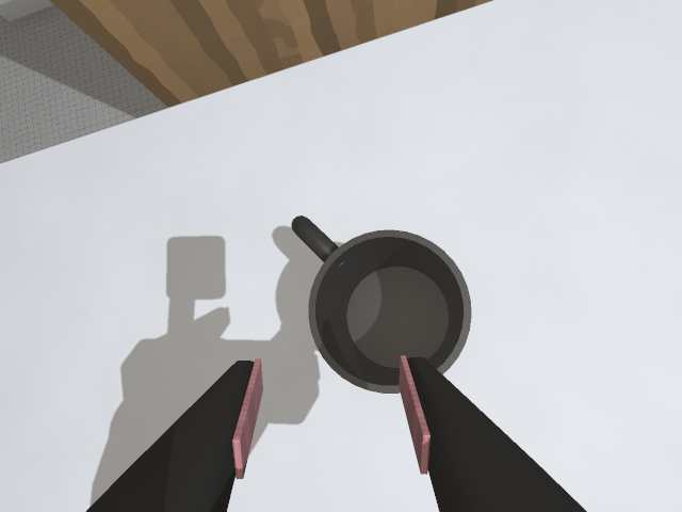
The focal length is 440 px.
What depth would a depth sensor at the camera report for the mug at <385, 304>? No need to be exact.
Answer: around 27 cm
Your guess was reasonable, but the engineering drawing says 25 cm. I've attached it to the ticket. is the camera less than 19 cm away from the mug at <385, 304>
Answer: no
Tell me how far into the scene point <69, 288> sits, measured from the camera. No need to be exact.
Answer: around 29 cm
